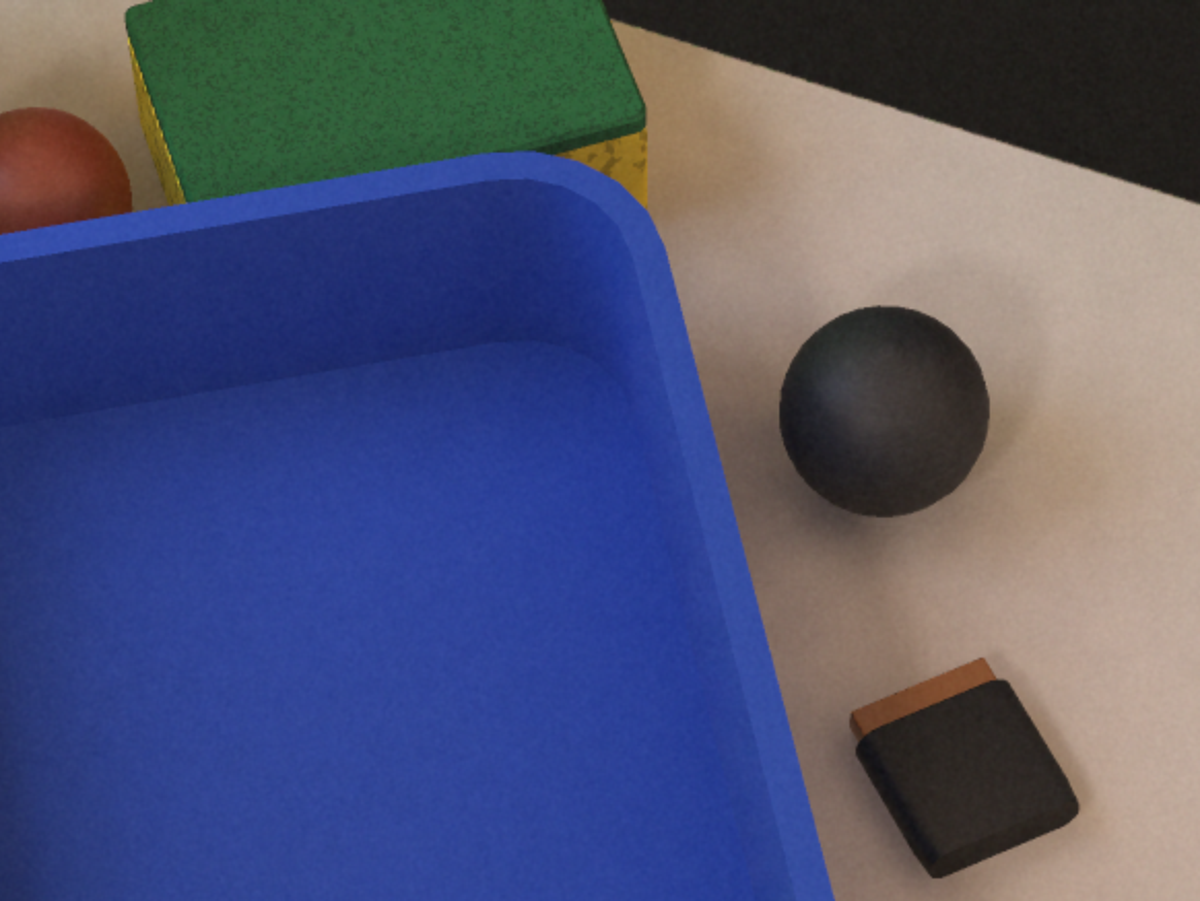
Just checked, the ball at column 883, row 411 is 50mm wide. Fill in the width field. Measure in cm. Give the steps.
Physical size = 5.0 cm, as given
So the width is 5.0 cm.
